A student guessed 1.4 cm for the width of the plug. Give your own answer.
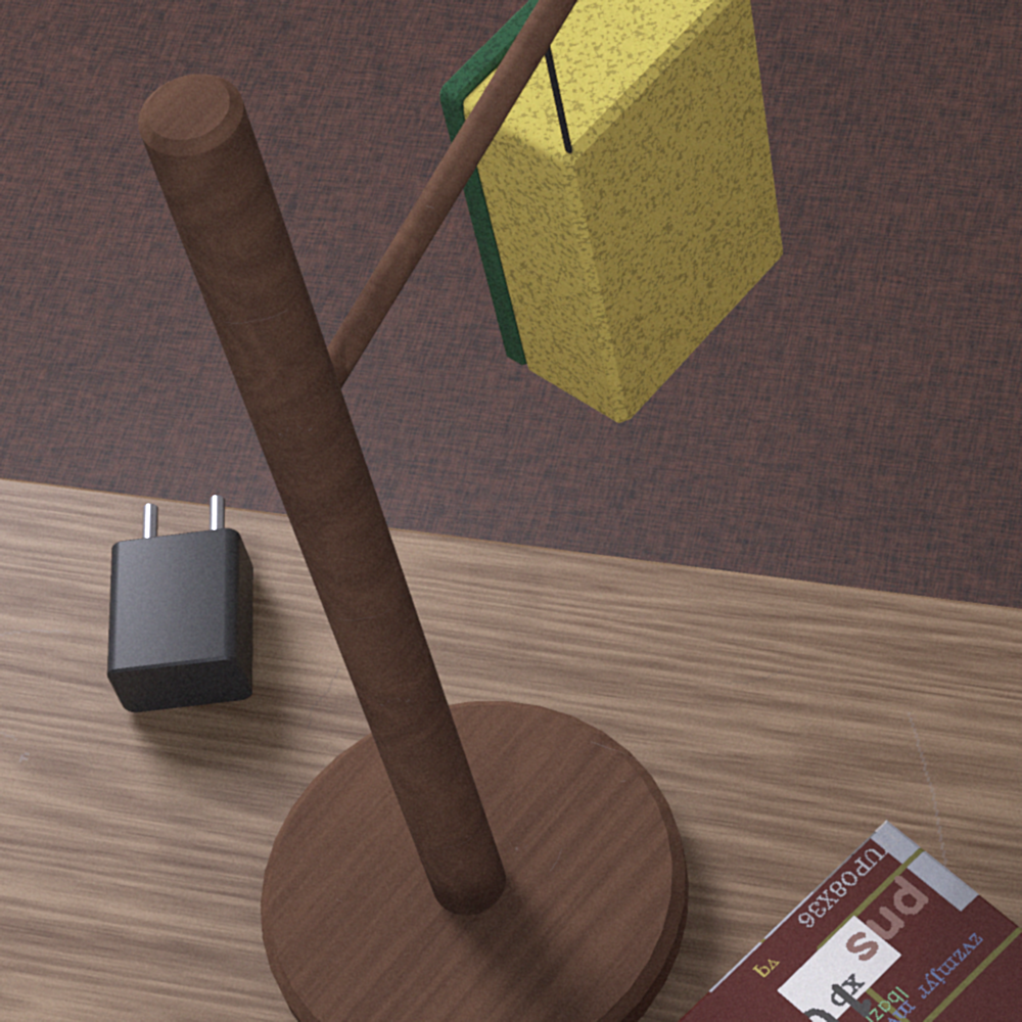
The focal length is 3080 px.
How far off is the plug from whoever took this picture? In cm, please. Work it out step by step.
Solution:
Actual size ≈ 3.9 cm
Edge pixels: (109, 604), (252, 604)
Size in the image = 252 - 109 = 143 px
Distance from the camera = focal length * actual size / size in the image = 3080 * 3.9 / 143 = 84.0 cm
